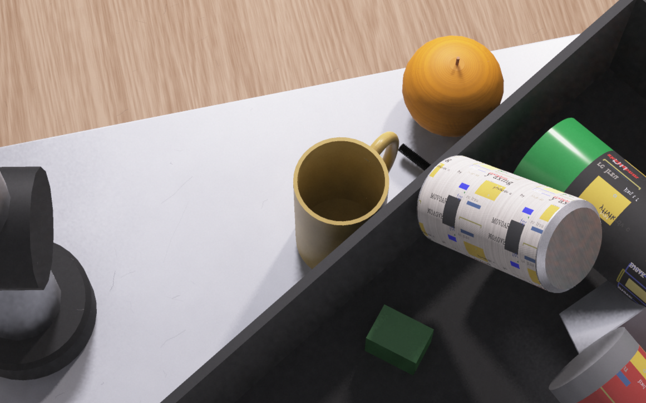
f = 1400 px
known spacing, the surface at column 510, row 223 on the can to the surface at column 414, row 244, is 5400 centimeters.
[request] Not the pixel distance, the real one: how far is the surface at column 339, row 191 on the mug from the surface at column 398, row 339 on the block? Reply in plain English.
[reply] Around 13.7 centimeters.
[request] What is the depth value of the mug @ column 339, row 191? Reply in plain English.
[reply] Depth: 111.8 centimeters.
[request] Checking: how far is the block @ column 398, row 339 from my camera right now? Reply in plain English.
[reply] Around 105.2 centimeters.
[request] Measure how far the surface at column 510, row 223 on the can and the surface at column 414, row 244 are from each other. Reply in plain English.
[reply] That 5400 centimeters doesn't fit this picture. I'd estimate 18.8 centimeters.
